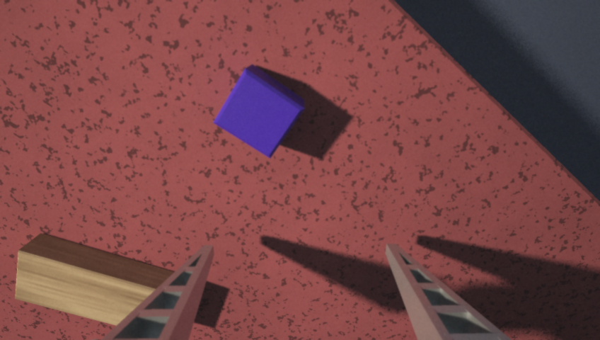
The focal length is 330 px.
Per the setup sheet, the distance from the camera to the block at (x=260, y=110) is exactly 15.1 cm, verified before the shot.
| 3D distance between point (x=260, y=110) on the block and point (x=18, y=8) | 12.9 cm. |
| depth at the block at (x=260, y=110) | 15.1 cm. |
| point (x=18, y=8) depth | 15.9 cm. |
